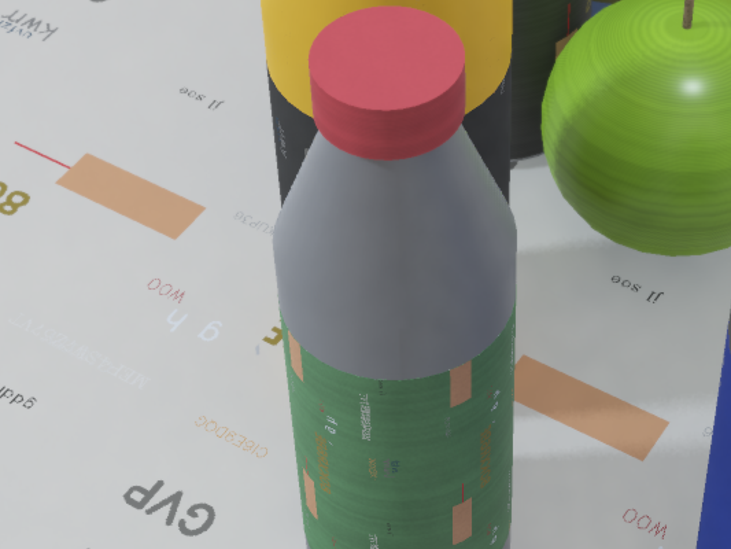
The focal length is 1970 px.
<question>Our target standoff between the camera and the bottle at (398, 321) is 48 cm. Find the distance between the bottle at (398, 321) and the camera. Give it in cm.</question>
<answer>The bottle at (398, 321) has a depth from the camera of 39.6 cm.</answer>
